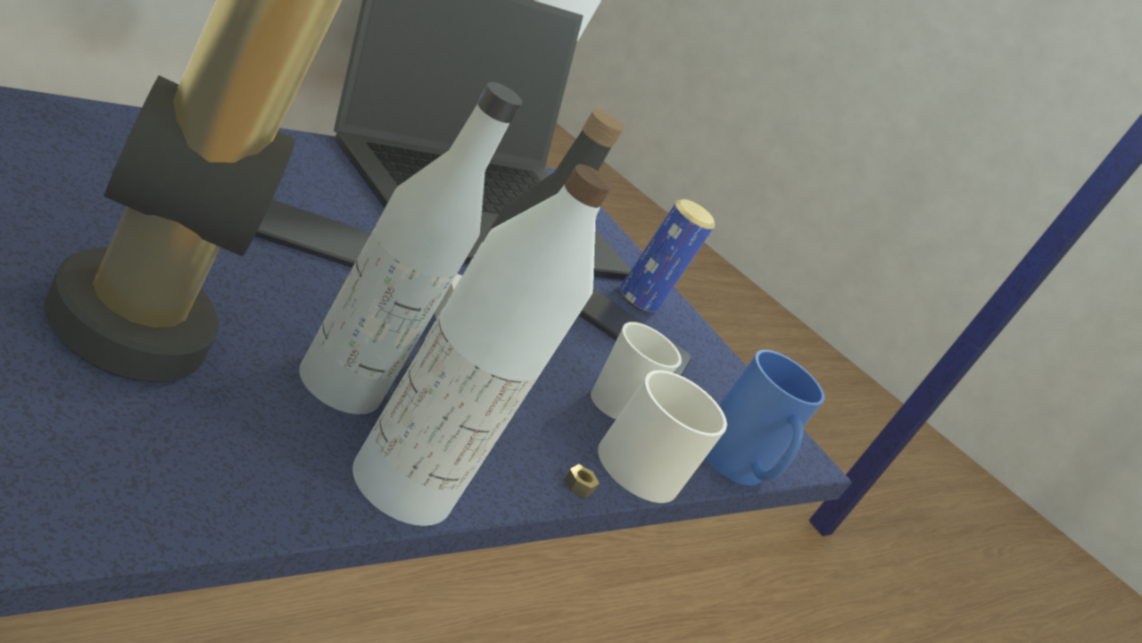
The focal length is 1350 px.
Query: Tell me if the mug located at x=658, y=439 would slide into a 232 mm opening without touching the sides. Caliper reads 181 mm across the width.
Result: Yes.
